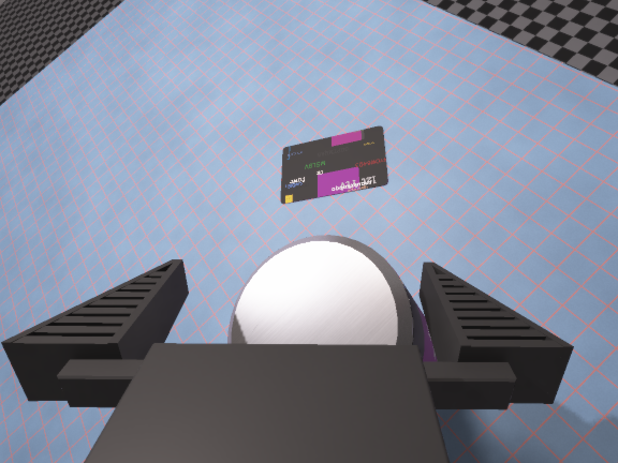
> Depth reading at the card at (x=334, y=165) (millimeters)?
297mm.
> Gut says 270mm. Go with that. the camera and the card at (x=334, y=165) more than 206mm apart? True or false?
True.
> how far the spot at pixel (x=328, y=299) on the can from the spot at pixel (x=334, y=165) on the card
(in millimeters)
185mm.
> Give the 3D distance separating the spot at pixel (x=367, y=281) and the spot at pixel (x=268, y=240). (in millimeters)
177mm.
